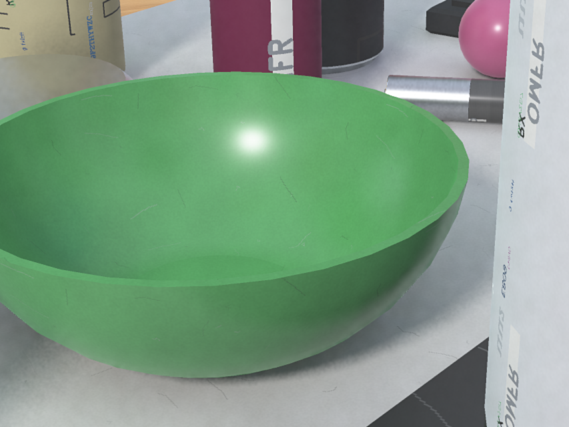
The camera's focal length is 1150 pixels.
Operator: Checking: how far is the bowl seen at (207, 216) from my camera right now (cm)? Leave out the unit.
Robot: 38.9
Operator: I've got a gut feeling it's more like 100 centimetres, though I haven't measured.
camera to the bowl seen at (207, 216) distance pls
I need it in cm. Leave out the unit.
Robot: 38.9
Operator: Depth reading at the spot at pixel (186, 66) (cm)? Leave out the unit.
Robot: 56.3
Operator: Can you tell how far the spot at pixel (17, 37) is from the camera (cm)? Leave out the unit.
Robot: 50.1
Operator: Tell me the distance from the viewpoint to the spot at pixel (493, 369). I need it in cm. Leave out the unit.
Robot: 22
